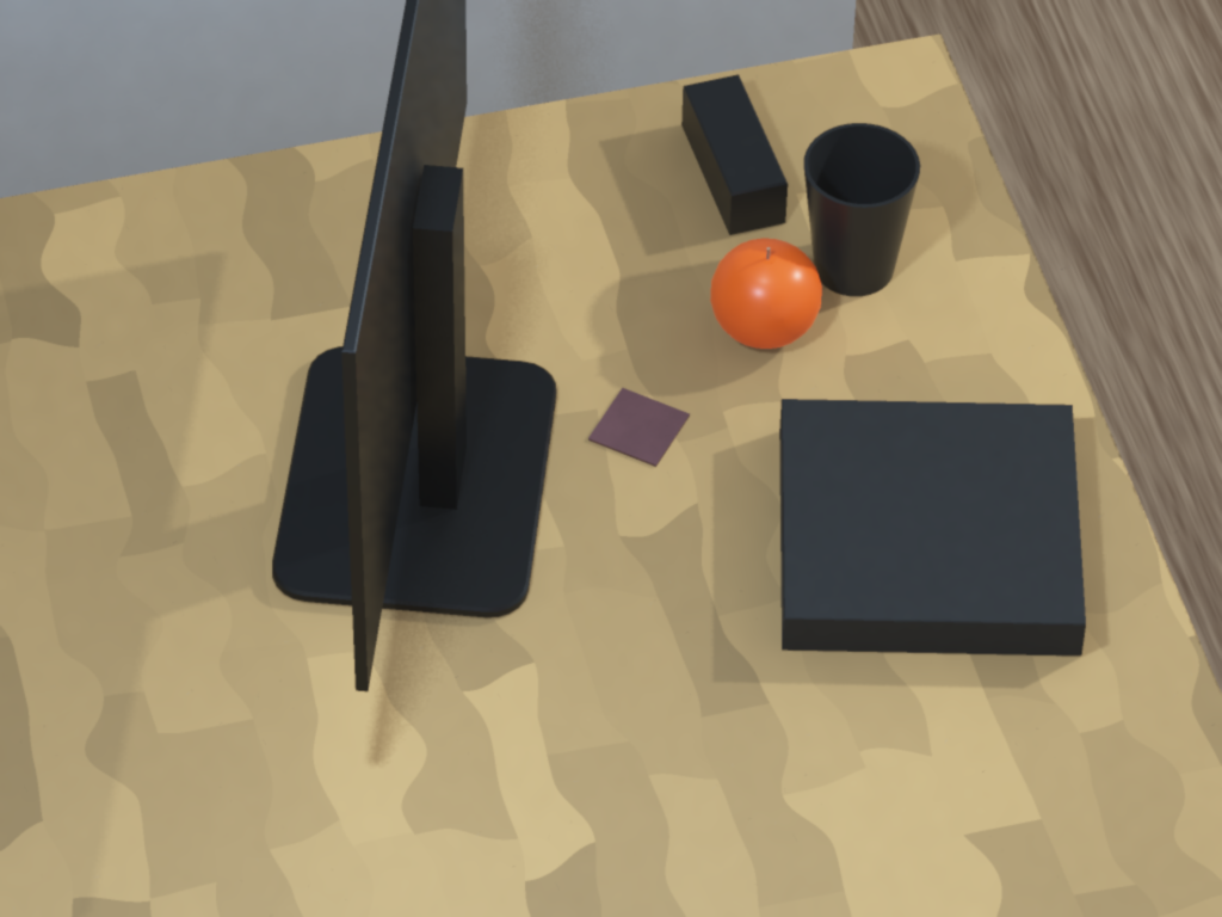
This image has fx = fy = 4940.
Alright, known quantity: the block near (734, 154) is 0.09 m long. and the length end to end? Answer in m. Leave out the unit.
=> 0.09
